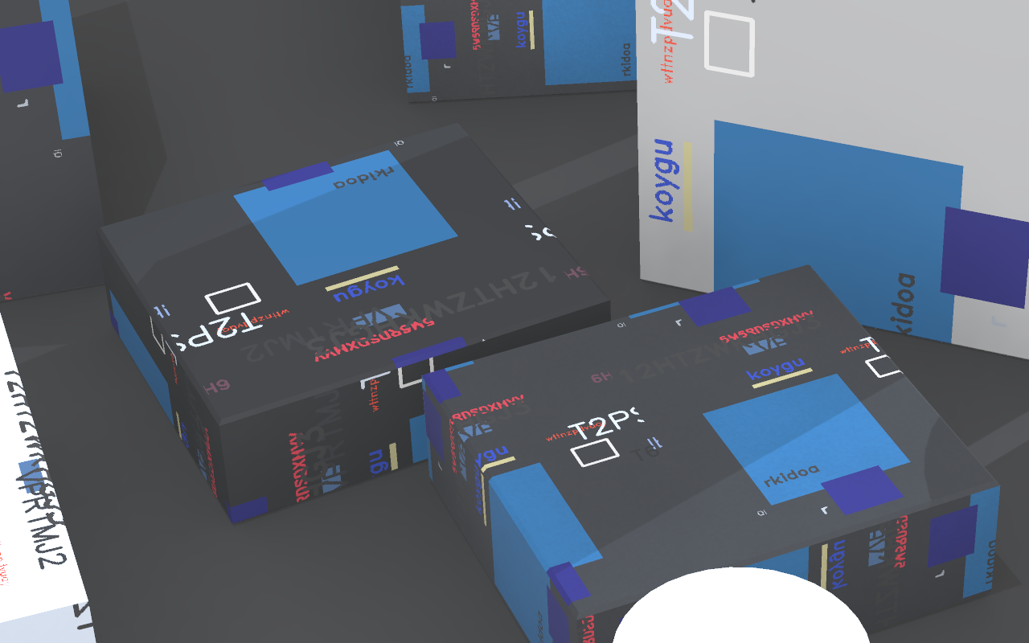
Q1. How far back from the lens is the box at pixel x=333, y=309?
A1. ~55.1 cm

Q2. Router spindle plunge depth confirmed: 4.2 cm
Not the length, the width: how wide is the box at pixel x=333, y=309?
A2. ~9 cm

